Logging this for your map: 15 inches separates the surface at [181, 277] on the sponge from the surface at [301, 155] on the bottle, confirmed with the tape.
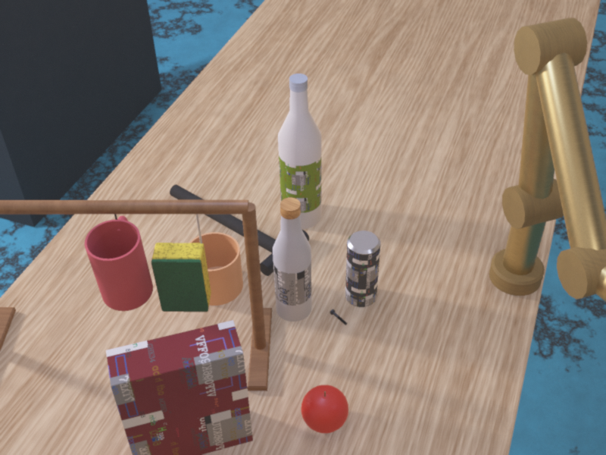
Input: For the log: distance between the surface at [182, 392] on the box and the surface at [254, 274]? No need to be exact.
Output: around 8 inches
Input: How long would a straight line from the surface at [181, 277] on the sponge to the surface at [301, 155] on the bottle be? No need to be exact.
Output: 15 inches
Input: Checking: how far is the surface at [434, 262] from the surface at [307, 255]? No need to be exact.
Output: around 12 inches
